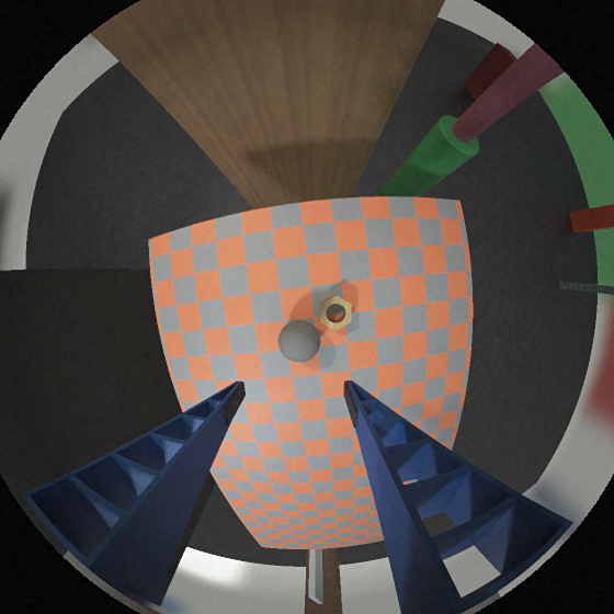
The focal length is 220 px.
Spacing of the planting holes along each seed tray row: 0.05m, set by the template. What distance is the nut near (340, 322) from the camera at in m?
0.268

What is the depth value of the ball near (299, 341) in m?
0.24

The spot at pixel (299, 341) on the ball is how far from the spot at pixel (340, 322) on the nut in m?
0.06

